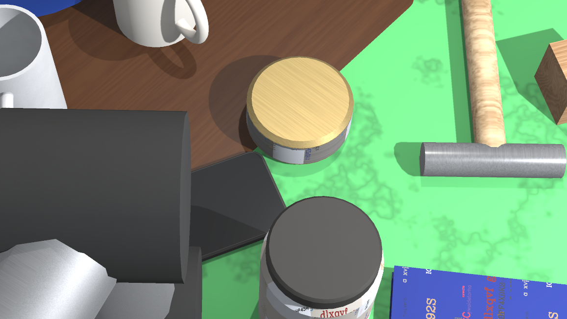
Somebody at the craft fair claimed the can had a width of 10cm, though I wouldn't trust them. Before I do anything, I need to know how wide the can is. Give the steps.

Depth ~ 82.5 cm
Edge pixels: (246, 110), (353, 110)
Apparent span = 353 - 246 = 107 px
Focal length ~ 1050 px
Real span = depth * apparent span / focal length = 82.5 * 107 / 1050 = 8.4 cm
